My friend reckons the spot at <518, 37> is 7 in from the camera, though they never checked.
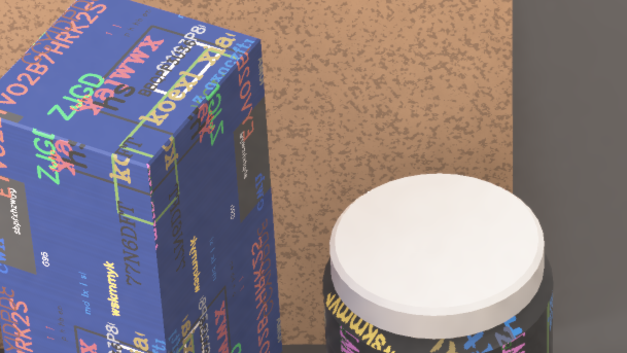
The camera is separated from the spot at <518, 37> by 54.9 in.
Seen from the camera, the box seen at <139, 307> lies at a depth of 40.4 in.
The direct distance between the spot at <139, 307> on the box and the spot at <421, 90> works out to 7.2 in.
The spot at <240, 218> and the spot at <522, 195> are 11 in apart.
